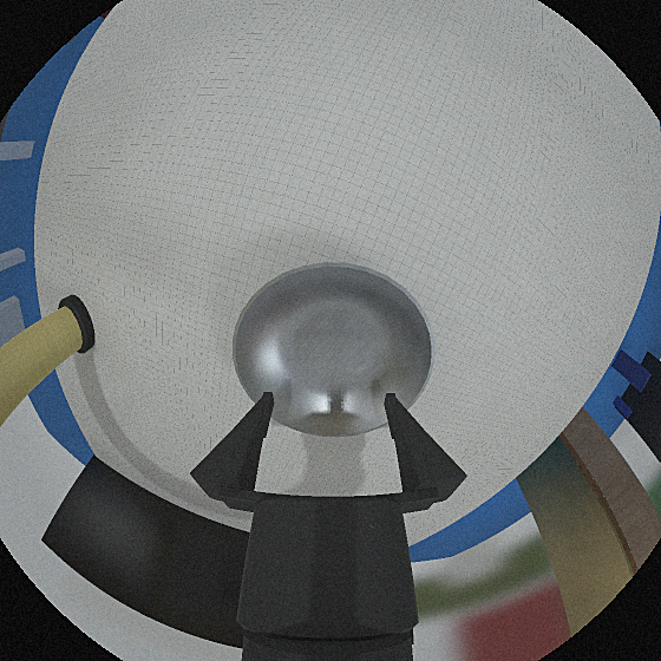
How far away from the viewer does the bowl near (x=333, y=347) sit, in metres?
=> 0.222 metres
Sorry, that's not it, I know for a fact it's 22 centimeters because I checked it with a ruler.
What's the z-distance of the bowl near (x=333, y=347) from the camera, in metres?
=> 0.22 metres
